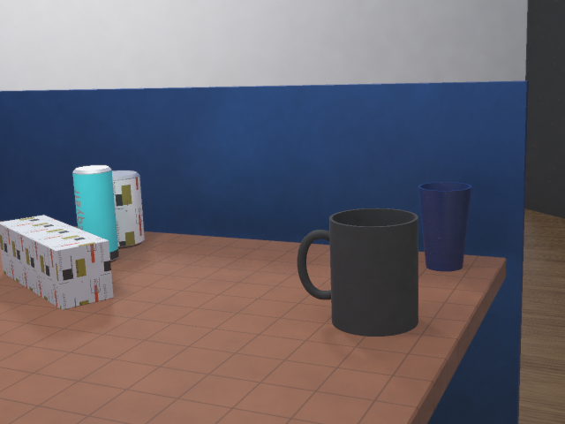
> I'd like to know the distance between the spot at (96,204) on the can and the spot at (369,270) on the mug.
approximately 0.459 m
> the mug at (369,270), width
approximately 0.126 m
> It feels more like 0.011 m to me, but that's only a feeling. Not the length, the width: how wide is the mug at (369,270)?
approximately 0.126 m
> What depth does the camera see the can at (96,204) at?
approximately 1.047 m
